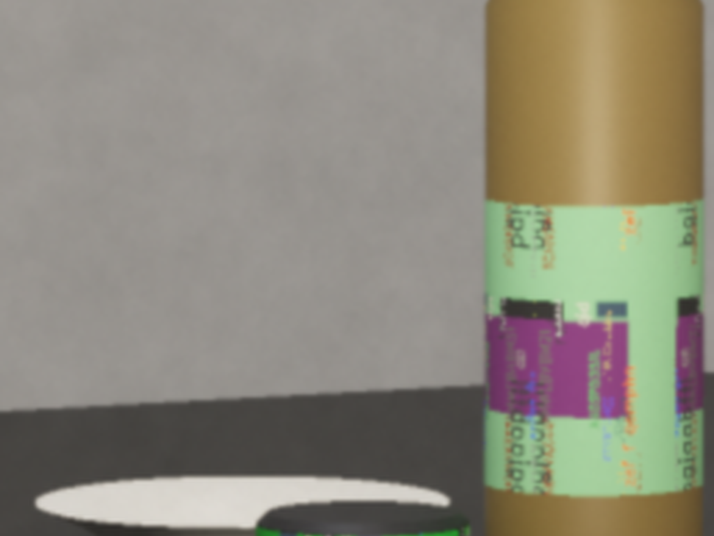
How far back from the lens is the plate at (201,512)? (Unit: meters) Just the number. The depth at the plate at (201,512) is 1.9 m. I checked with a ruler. 1.9
